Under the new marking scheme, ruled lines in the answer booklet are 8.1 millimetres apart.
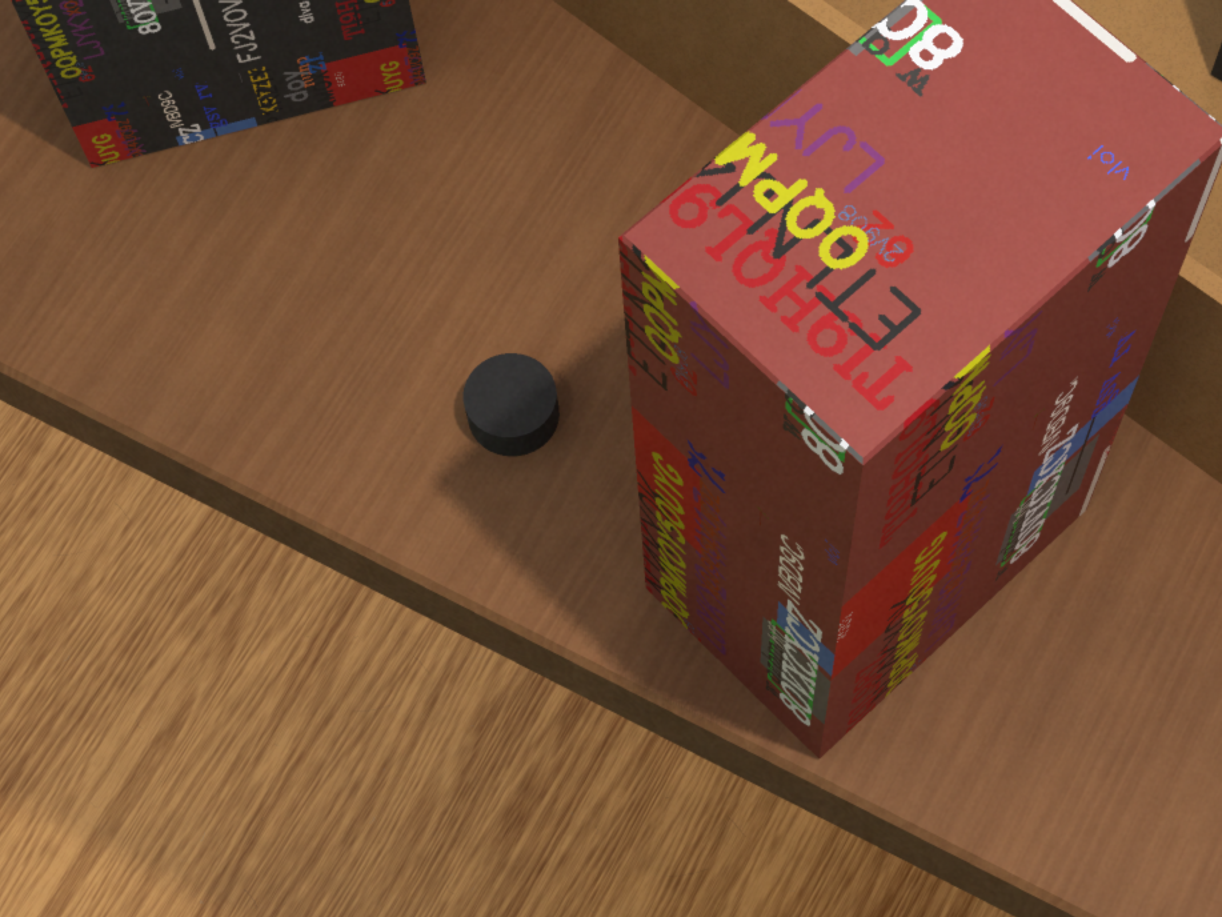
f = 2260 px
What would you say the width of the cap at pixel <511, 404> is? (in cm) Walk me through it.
Distance ≈ 58.4 cm
Edge pixels: (466, 415), (556, 394)
Apparent size = √((556 − 466)² + (415 − 394)²) = 92 px
Physical size = distance × apparent size / focal length = 58.4 × 92 / 2260 = 2.4 cm
